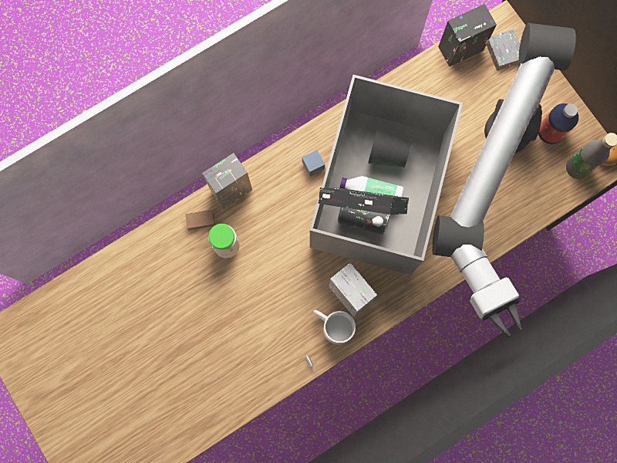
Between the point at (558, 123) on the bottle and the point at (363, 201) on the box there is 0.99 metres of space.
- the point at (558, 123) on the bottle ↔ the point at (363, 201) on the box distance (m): 0.99
